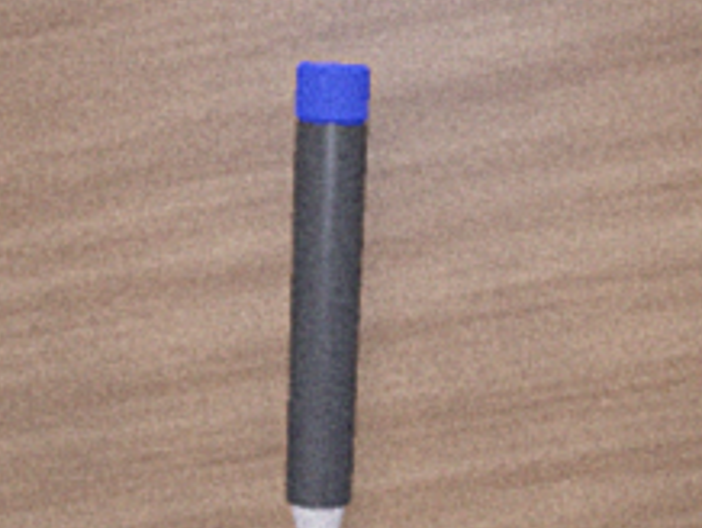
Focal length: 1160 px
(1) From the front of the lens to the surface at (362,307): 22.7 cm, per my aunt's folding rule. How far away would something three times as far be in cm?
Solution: 68.1 centimeters
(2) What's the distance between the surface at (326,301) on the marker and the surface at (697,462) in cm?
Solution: 8.4 centimeters
